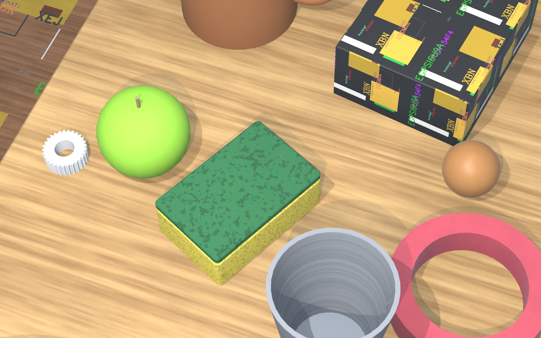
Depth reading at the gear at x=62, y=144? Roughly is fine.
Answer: 86 centimetres.
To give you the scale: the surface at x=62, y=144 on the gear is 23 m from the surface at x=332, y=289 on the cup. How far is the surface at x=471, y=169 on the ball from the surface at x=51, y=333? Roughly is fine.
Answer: 30 centimetres.
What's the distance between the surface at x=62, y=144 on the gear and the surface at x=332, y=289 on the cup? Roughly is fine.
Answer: I think there's been a mix-up: it looks like 23 centimetres, not 23 m.
